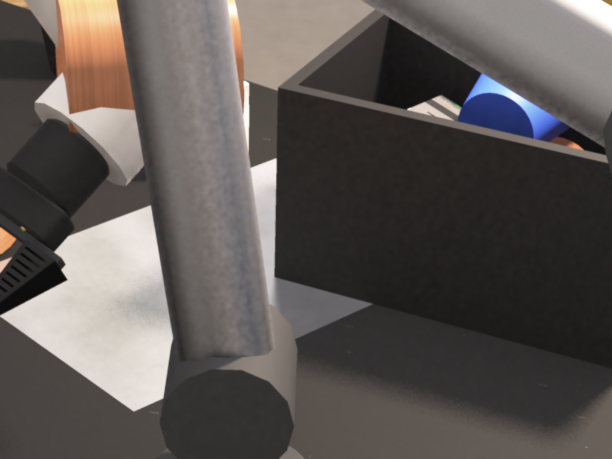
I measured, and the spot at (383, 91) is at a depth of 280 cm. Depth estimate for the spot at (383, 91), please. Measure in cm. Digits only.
280
